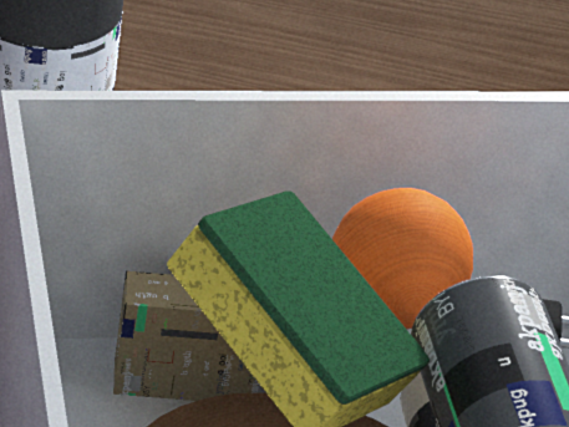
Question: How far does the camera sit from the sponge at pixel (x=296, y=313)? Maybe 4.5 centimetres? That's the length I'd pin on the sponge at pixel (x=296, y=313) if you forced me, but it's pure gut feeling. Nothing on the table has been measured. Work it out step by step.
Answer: Physical size ≈ 11.7 cm
Endpoints: (217, 212), (375, 409)
Size in pixels = √((375 - 217)² + (409 - 212)²) = 253 px
Focal length ≈ 1860 px
Depth = focal length × physical size / size in pixels = 1860 × 11.7 / 253 = 86.0 cm
